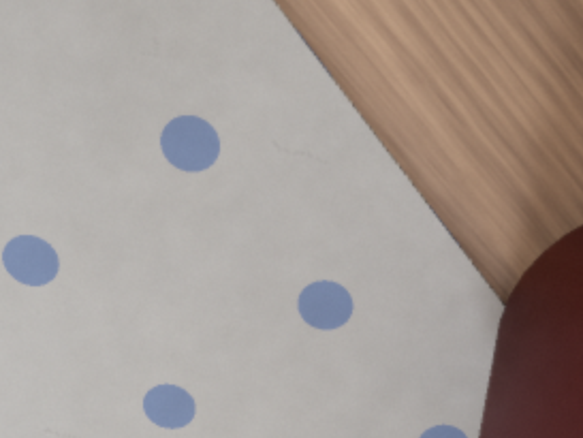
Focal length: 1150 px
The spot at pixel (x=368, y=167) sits 185 mm from the camera.
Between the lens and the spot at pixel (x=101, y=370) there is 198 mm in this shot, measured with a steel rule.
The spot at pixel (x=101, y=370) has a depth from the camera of 198 mm.
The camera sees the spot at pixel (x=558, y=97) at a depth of 173 mm.
